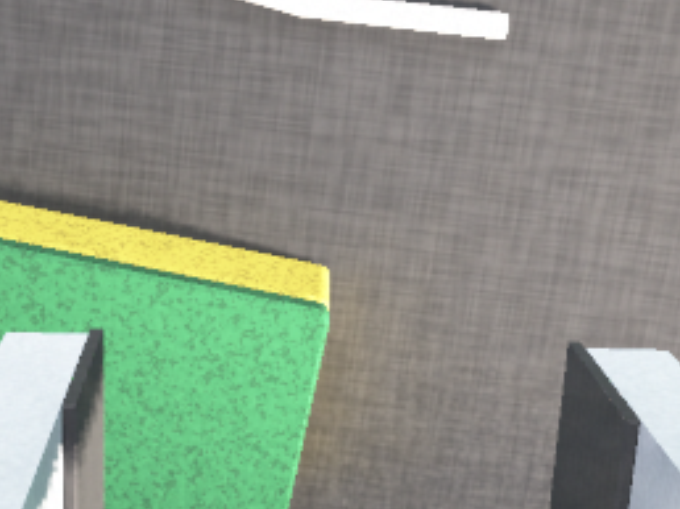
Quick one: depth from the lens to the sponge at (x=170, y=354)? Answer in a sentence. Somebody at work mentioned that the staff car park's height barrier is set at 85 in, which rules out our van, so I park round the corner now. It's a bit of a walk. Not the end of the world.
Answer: The camera sees the sponge at (x=170, y=354) at a depth of 8.9 in.
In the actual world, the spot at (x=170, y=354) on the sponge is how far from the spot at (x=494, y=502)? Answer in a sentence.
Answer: The segment joining the spot at (x=170, y=354) on the sponge and the spot at (x=494, y=502) has a length of 3.8 in.
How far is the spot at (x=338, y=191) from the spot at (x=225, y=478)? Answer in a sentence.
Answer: The vector from the spot at (x=338, y=191) to the spot at (x=225, y=478) has a length of 2.8 in.
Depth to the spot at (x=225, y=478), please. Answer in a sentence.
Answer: The spot at (x=225, y=478) sits 9.3 in from the camera.
